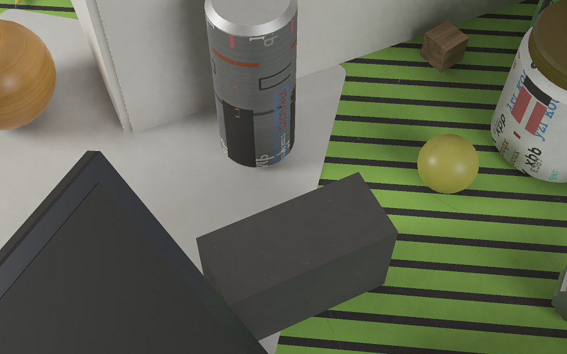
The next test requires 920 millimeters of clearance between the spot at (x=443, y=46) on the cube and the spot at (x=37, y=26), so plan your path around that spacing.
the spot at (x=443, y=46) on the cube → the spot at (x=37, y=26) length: 325 millimeters
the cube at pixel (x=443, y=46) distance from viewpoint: 535 millimeters
